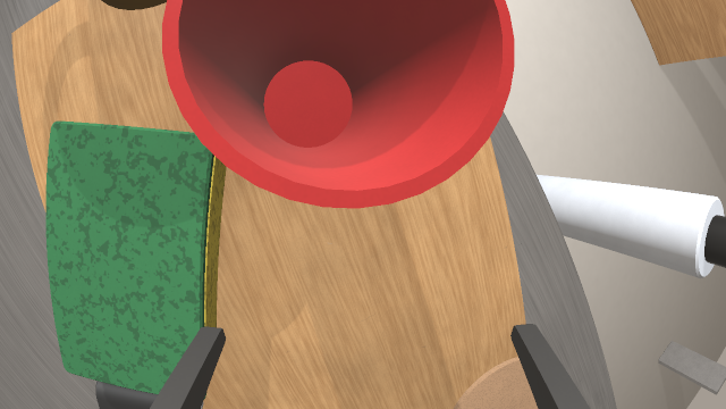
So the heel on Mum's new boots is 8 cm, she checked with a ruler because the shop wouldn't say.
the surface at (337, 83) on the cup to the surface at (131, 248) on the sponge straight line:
11 cm.
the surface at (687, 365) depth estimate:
152 cm.
